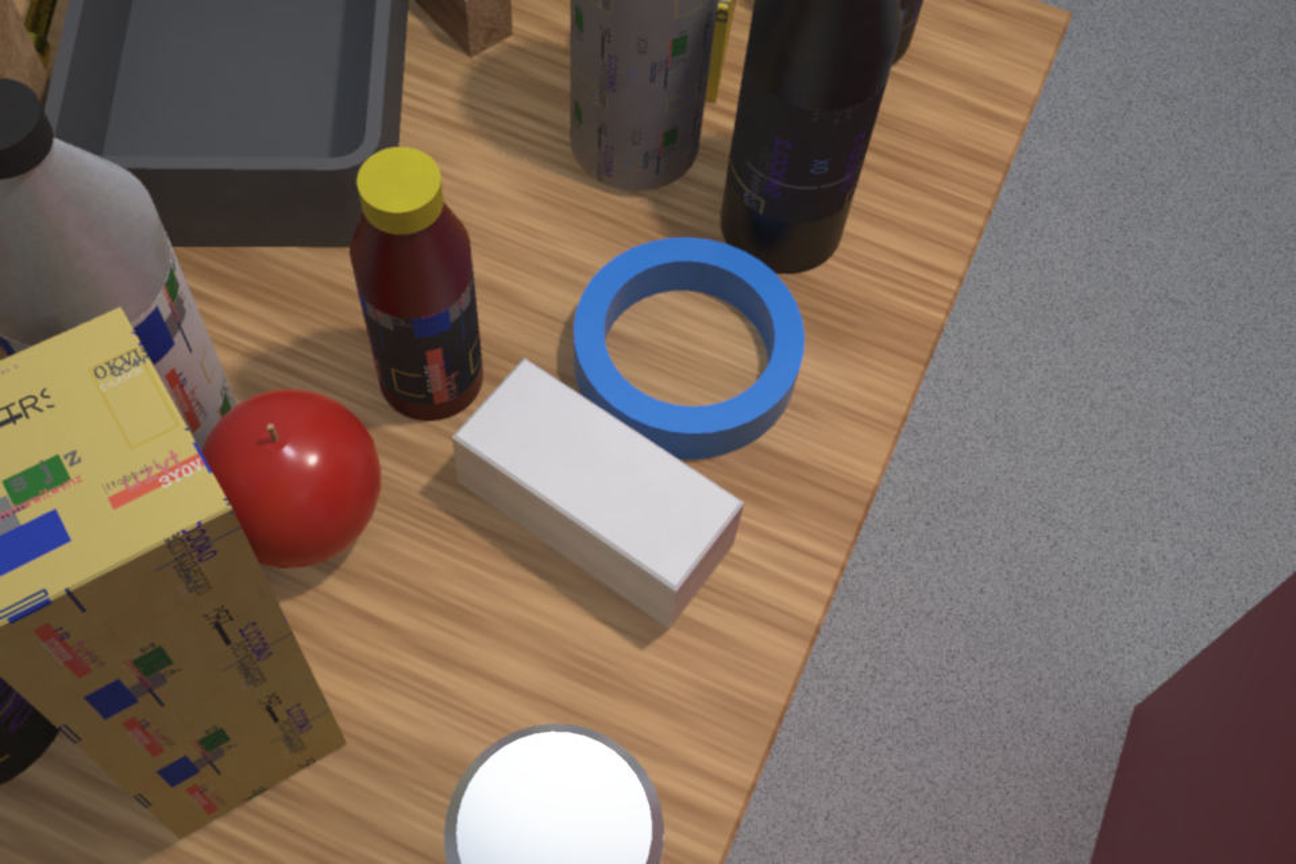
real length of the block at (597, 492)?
0.116 m

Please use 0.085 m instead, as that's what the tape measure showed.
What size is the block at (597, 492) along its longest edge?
0.085 m

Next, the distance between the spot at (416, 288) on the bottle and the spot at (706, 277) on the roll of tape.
0.12 m

